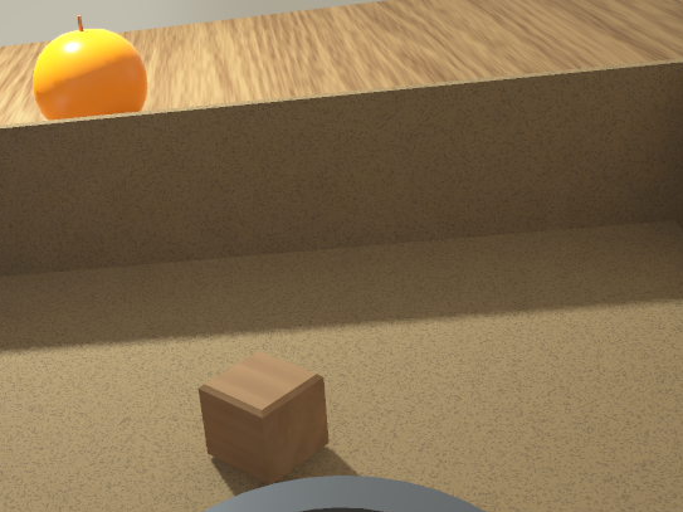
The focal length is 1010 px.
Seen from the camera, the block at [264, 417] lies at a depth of 30.2 centimeters.
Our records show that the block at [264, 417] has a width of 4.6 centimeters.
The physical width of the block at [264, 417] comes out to 4.6 centimeters.
